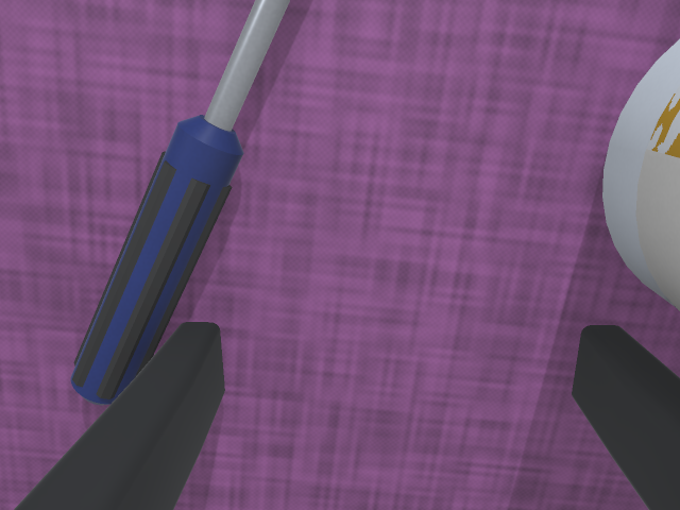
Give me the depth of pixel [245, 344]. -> About 132 mm.
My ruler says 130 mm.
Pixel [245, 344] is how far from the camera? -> 130 mm.
